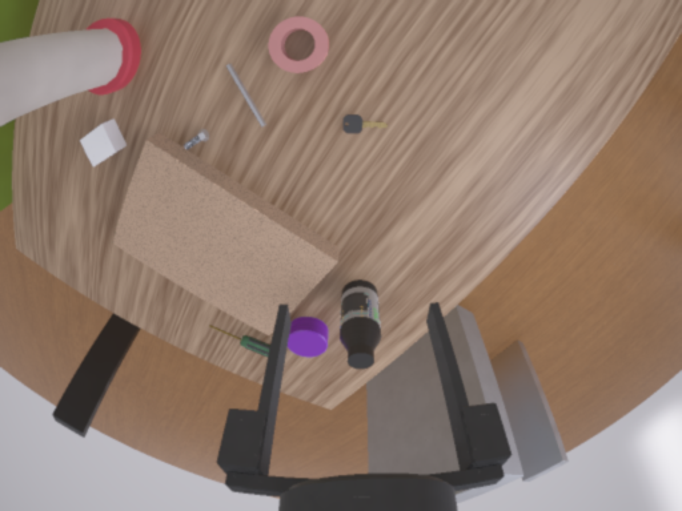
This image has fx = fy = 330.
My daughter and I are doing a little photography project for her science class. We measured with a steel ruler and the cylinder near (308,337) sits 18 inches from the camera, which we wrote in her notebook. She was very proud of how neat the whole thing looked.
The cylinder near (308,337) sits 18 inches from the camera.
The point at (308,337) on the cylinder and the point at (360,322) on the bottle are 5 inches apart.
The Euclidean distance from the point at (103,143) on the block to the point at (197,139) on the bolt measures 5 inches.
